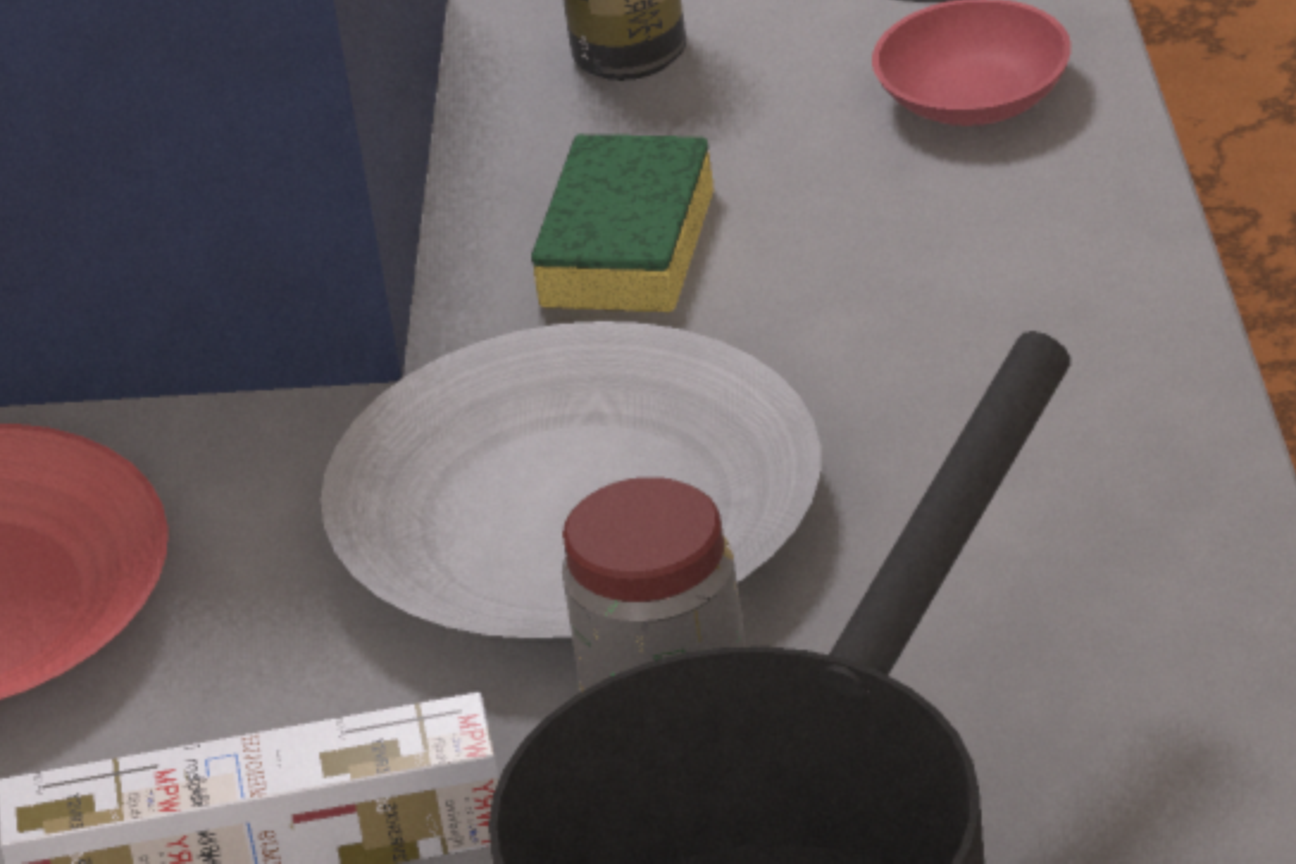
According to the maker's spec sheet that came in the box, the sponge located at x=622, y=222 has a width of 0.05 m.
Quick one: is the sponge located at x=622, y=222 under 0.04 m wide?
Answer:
no
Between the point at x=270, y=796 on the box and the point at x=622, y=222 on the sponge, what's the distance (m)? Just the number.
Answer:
0.29
